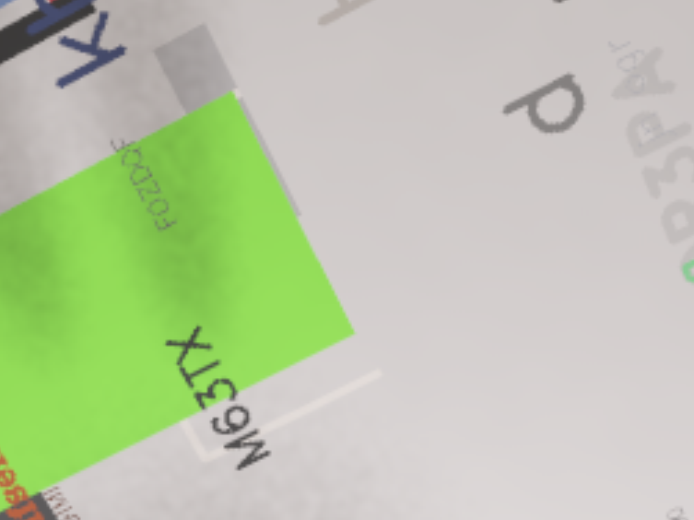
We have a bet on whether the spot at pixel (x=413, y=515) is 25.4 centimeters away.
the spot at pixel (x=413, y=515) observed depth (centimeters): 19.4
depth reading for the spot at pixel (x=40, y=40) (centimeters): 15.8
